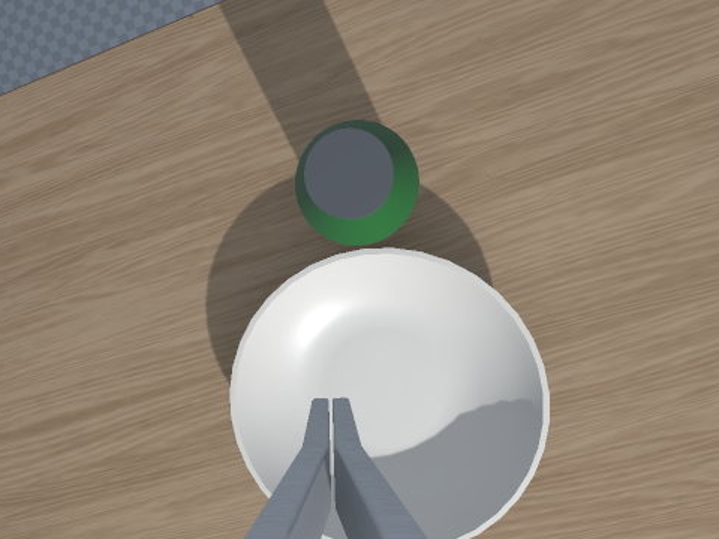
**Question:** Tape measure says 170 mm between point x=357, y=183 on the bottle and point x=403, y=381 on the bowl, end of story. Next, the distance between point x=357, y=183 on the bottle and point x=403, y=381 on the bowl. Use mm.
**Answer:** According to the information above, 170 millimeters.

